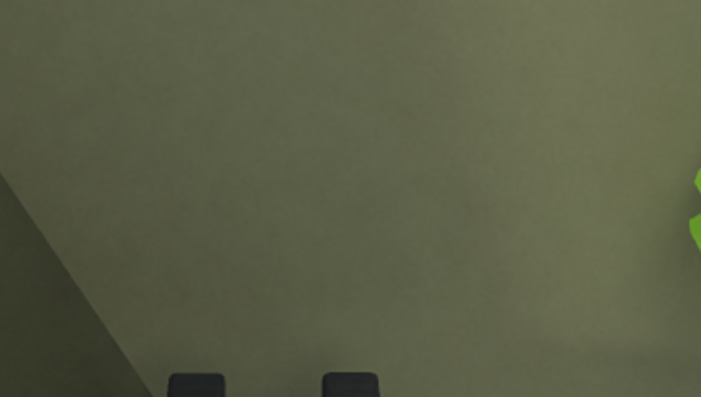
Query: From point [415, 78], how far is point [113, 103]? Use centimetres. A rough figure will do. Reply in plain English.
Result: Measured point to point, point [415, 78] and point [113, 103] are 4 cm apart.
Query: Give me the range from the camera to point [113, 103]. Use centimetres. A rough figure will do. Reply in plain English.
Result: Along the camera's viewing axis, point [113, 103] is 11 cm out.
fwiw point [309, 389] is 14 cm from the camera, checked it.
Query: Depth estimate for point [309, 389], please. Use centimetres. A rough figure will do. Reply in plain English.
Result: Point [309, 389] is at a depth of 14 cm.
